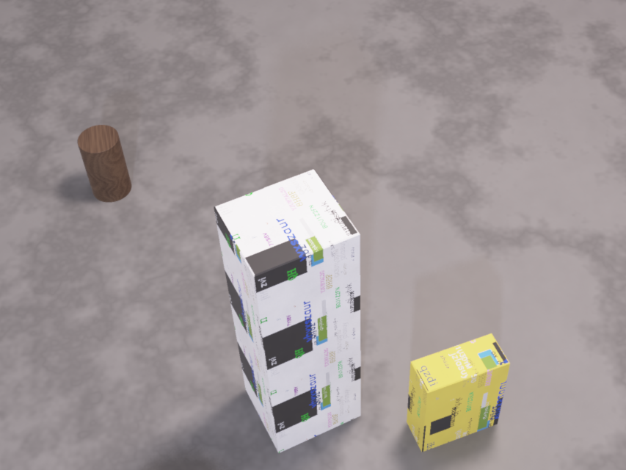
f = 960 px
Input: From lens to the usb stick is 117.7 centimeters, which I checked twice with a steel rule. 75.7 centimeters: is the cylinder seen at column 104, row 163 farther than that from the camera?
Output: yes
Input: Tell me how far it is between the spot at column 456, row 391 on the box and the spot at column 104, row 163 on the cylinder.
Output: Estimated: 40.5 centimeters.
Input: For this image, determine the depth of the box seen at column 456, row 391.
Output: 69.6 centimeters, roughly.
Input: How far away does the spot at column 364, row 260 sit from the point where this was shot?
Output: Roughly 87.7 centimeters from the viewpoint.
